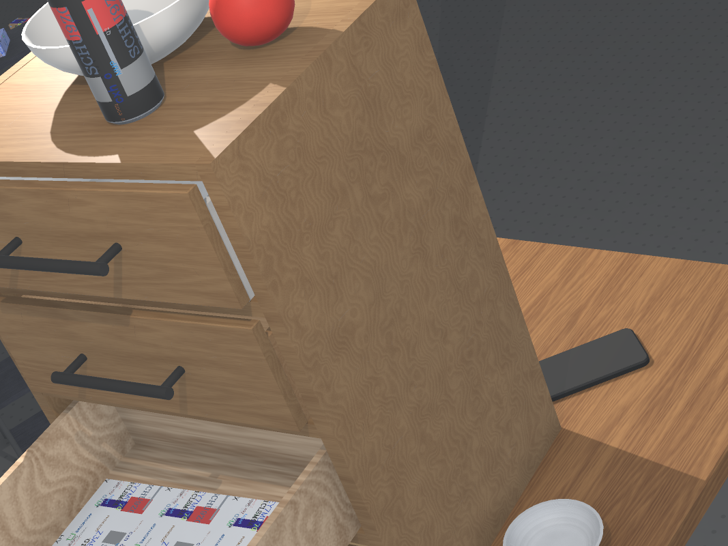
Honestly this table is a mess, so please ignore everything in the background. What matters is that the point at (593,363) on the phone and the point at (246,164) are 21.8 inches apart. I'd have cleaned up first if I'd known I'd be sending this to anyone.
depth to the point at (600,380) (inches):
53.4
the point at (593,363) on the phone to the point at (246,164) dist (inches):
21.8
